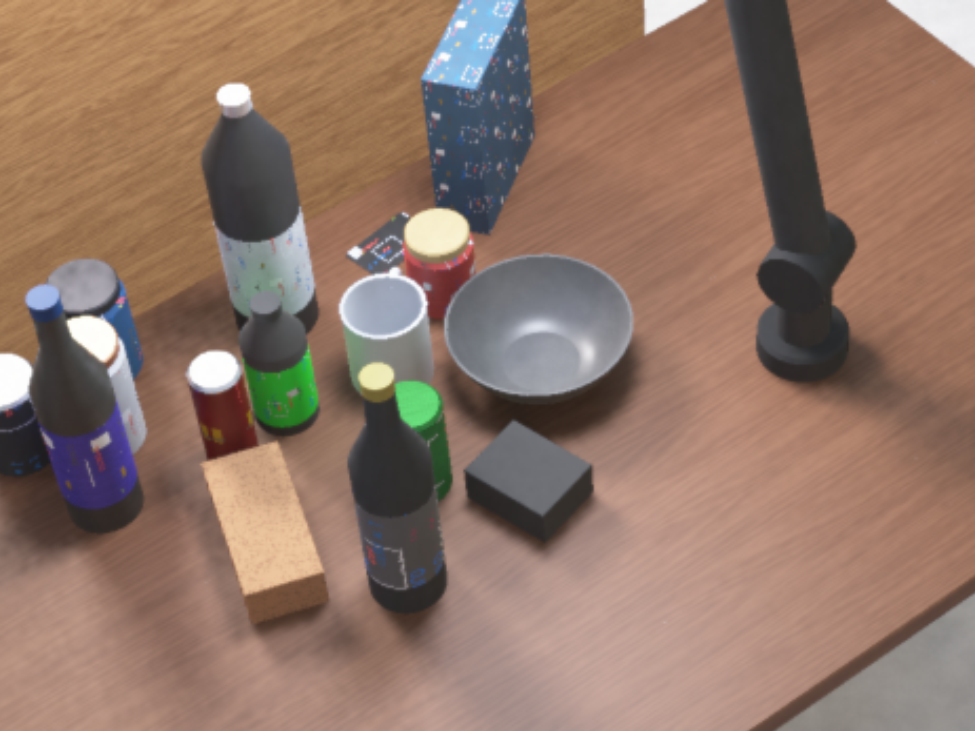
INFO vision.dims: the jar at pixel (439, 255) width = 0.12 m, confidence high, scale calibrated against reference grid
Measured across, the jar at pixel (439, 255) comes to 0.12 m.
